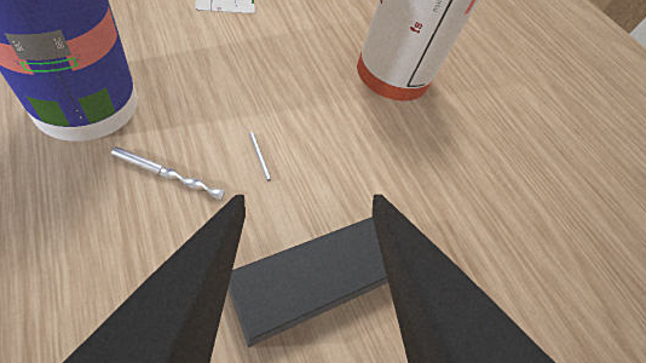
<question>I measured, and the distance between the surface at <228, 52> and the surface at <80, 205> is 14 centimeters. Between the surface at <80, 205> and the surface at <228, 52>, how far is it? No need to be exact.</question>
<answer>14 centimeters</answer>
